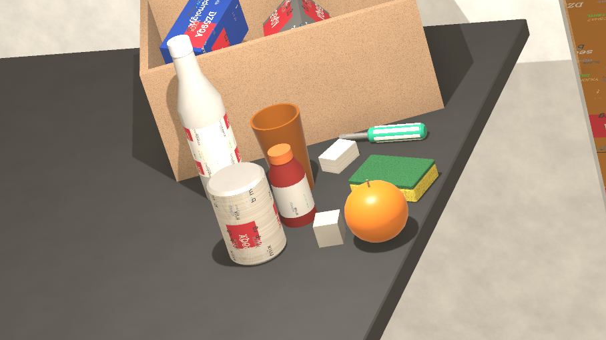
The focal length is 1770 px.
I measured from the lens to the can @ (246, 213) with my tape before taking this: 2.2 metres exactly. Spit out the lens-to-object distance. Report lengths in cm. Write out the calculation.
Distance from the camera = 220.0 cm (from the question)
There's nothing to calculate: the depth is 220.0 cm.
